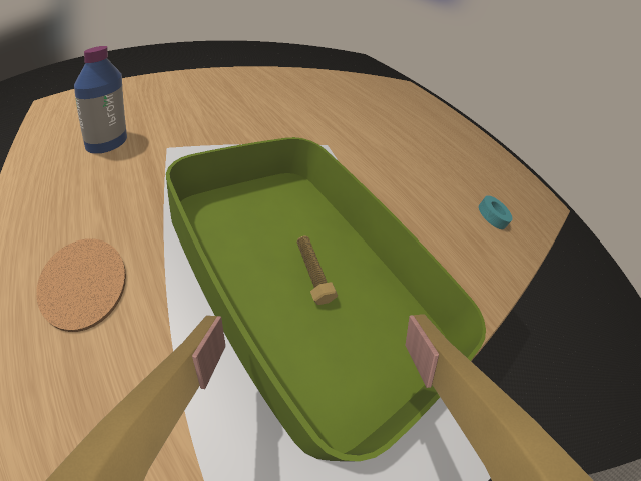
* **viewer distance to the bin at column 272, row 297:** 230 millimeters
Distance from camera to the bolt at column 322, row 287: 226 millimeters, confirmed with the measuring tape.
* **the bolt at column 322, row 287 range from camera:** 226 millimeters
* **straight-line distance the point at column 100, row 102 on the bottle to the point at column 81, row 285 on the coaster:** 213 millimeters
